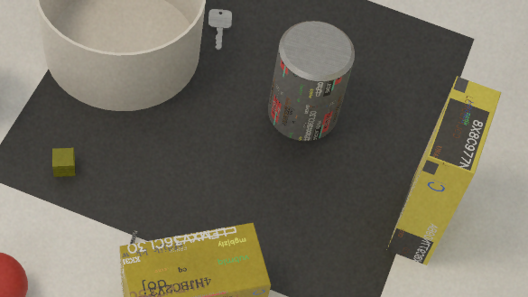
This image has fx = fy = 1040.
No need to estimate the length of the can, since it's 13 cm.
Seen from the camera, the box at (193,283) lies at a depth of 93.8 cm.
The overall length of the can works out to 13 cm.
